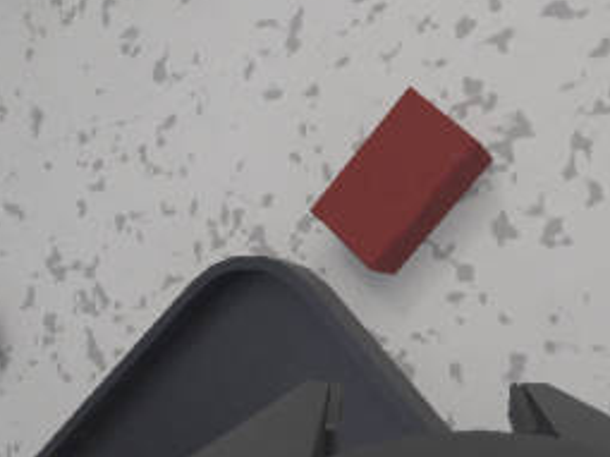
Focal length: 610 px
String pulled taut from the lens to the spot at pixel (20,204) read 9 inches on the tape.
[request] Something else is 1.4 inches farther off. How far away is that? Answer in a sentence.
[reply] Going by the figure you gave, it's 10.4 inches.
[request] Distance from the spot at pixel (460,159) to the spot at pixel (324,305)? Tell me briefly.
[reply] 1.9 inches
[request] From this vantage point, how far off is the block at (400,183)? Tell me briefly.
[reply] Depth: 5.6 inches.
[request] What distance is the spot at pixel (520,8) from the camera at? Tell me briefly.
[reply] 6 inches from the camera.
